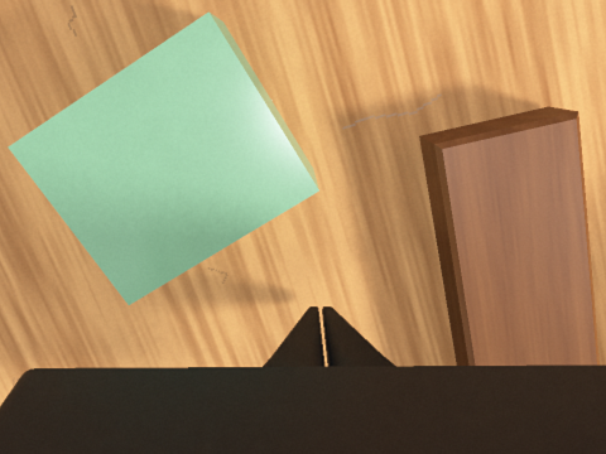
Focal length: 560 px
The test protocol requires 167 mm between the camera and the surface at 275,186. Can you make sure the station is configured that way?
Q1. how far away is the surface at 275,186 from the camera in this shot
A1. Looks like 134 mm.

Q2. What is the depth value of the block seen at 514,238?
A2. It's 151 mm away.

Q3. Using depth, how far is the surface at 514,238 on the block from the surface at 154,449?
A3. It's about 109 mm.

